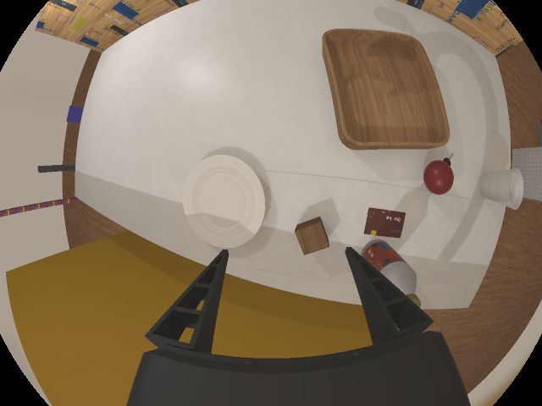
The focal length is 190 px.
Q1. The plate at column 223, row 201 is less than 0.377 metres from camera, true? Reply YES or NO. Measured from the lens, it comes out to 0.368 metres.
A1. YES

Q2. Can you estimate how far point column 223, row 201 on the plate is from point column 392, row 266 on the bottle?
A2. roughly 0.318 metres

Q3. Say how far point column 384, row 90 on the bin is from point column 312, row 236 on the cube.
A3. roughly 0.309 metres

